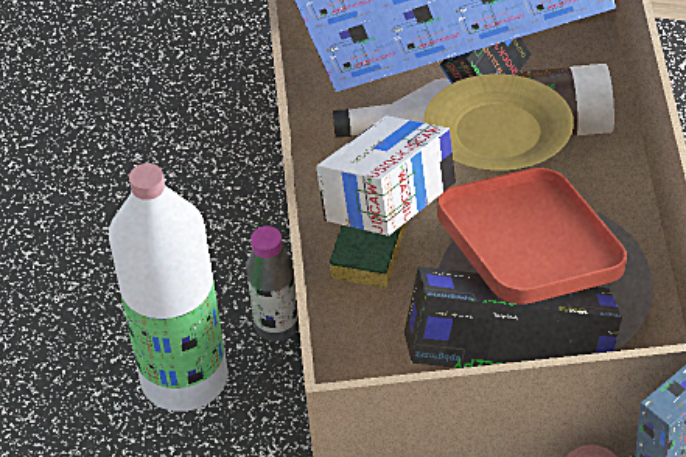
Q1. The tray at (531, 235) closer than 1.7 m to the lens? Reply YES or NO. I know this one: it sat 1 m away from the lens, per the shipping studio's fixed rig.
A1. YES

